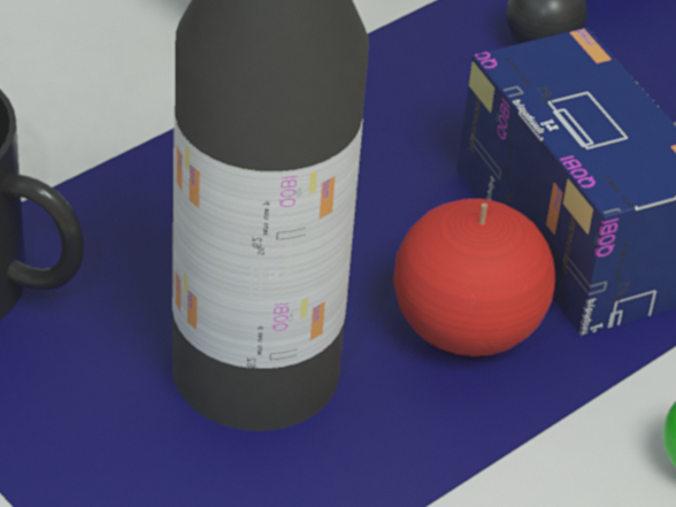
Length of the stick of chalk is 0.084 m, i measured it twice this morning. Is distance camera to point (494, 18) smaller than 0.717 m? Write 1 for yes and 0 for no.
0
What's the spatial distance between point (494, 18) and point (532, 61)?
0.156 m.
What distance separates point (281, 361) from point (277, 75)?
0.152 m.
